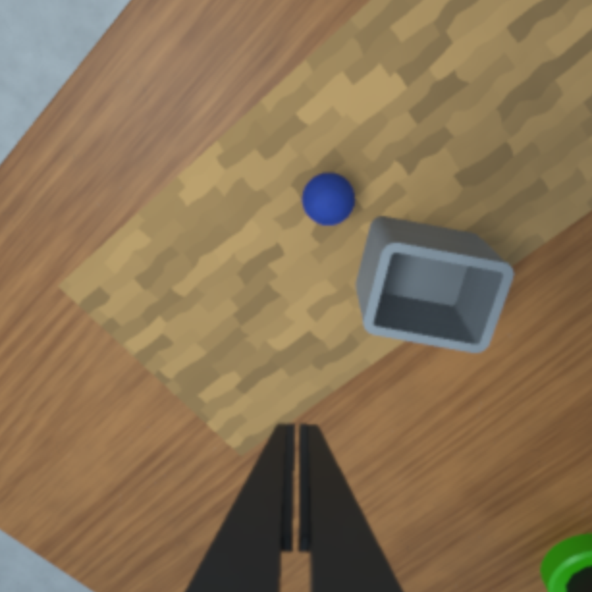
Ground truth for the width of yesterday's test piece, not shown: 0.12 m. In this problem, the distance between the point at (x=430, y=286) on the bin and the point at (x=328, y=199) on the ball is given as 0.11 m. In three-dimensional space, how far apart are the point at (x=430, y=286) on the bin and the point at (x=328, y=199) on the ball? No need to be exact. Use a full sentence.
Between the point at (x=430, y=286) on the bin and the point at (x=328, y=199) on the ball, the distance is 0.11 m.
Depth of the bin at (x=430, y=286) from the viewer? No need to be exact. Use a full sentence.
Seen from the camera, the bin at (x=430, y=286) lies at a depth of 0.37 m.
